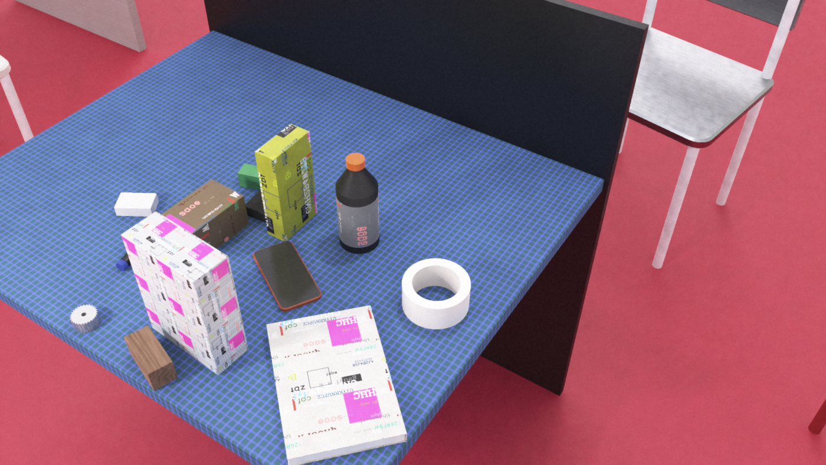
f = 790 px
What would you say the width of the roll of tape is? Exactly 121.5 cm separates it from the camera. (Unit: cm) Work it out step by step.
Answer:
Depth: about 121.5 cm (given)
Edges: (402, 293), (469, 293)
Apparent size = 469 - 402 = 67 px
Physical size = depth * apparent size / focal length = 121.5 * 67 / 790 = 10.3 cm
